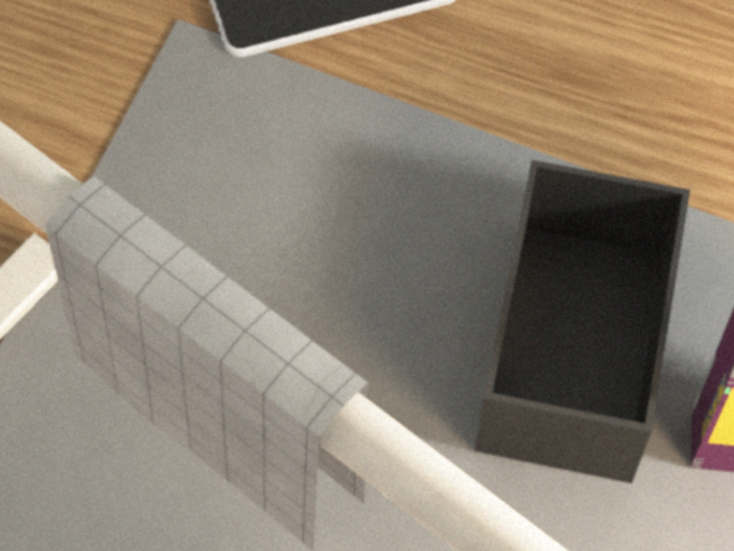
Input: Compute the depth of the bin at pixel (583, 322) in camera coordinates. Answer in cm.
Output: 125 cm.
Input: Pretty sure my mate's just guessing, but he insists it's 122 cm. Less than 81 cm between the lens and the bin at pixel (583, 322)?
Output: No.
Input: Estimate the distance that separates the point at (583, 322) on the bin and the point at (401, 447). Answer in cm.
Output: 42 cm.
